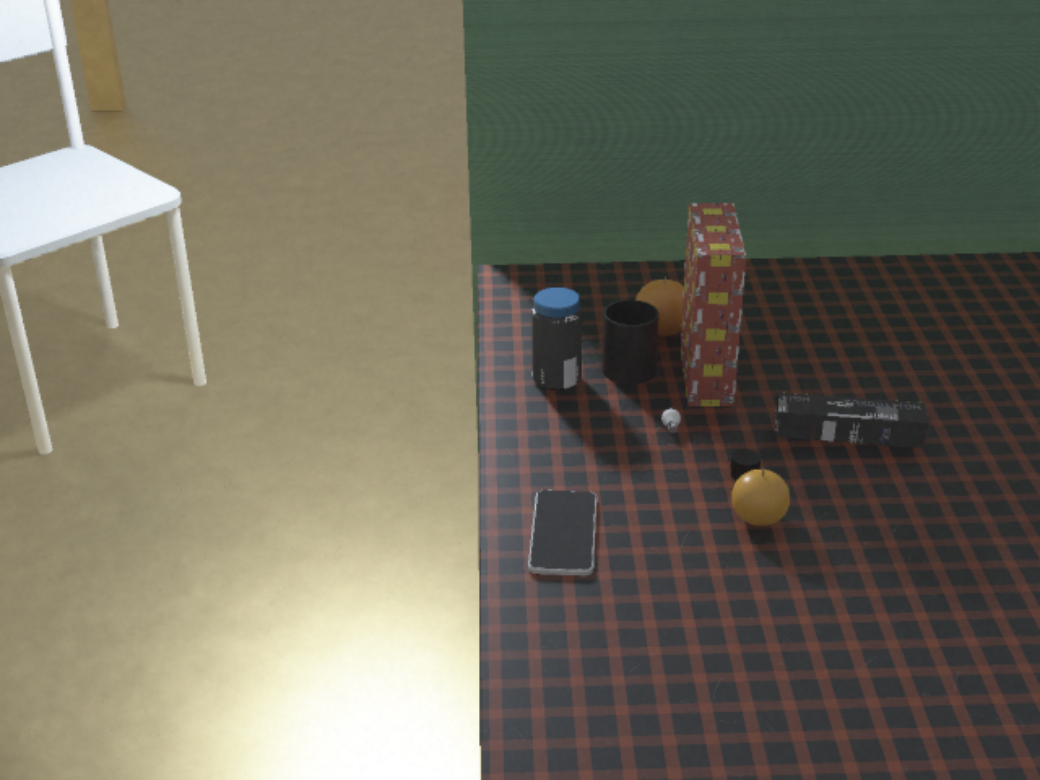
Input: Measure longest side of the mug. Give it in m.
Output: 0.12
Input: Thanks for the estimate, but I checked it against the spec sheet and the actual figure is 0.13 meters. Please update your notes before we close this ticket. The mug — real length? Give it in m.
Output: 0.13
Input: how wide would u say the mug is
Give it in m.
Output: 0.08
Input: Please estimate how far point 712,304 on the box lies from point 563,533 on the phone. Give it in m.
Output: 0.41
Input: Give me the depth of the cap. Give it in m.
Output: 1.82
